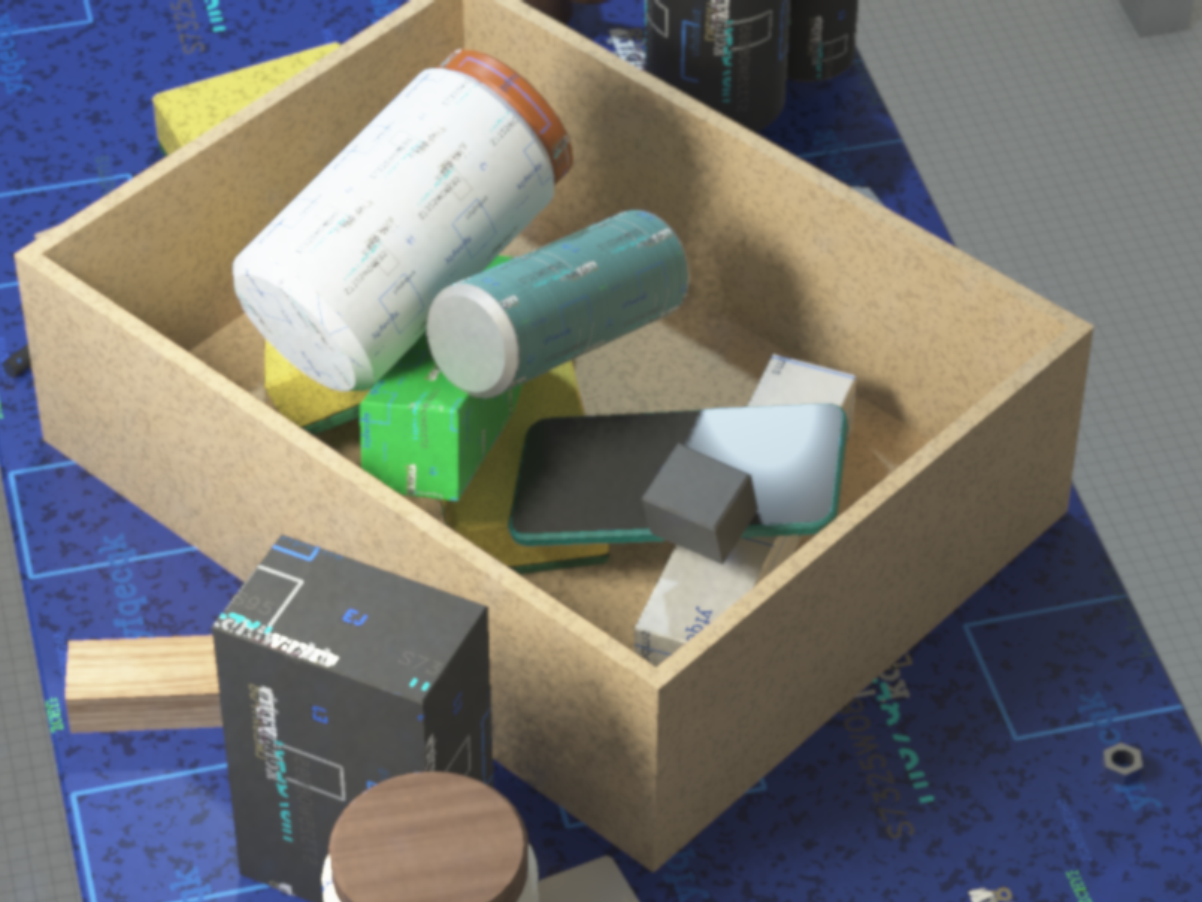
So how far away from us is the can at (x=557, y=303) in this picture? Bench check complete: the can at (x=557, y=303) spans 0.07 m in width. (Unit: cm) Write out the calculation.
Physical size = 7.0 cm (from the question)
Endpoints: (536, 250), (581, 354)
Apparent size = √((581 − 536)² + (354 − 250)²) = 113 px
Focal length ≈ 3440 px
Depth = focal length × physical size / apparent size = 3440 × 7.0 / 113 = 213.1 cm
